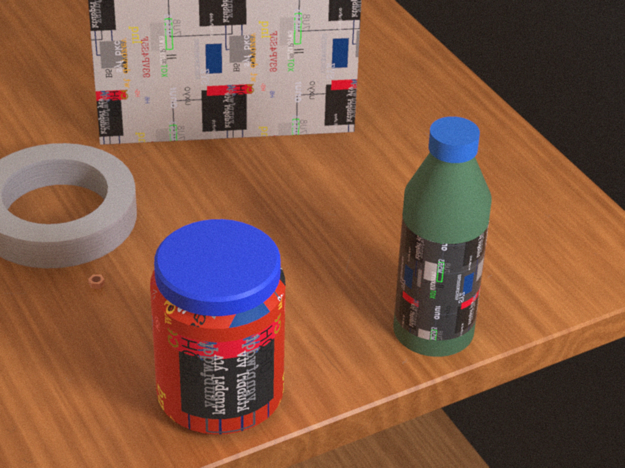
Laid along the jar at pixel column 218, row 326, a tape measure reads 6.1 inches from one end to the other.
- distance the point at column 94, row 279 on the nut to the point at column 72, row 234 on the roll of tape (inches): 1.6
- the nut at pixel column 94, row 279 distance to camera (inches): 46.9
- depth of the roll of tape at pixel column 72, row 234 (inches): 47
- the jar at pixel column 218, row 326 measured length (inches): 6.1
